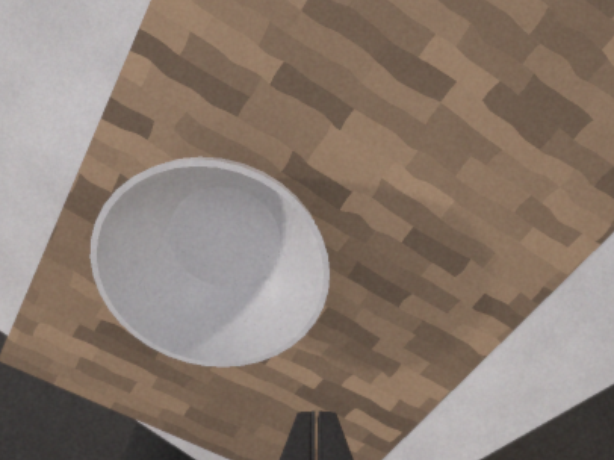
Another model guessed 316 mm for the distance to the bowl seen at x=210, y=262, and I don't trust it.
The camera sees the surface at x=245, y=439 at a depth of 352 mm.
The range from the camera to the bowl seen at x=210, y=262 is 286 mm.
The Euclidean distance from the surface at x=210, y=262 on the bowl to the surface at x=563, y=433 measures 1464 mm.
